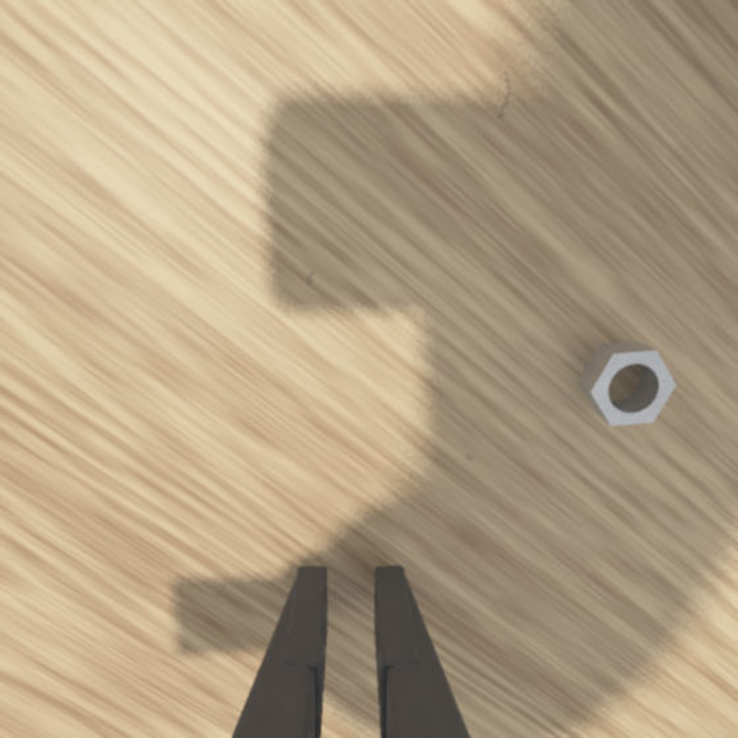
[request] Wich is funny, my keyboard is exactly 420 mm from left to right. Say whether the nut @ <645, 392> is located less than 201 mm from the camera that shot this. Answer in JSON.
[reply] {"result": true}
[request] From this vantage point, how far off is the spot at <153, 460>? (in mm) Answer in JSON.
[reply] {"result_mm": 154}
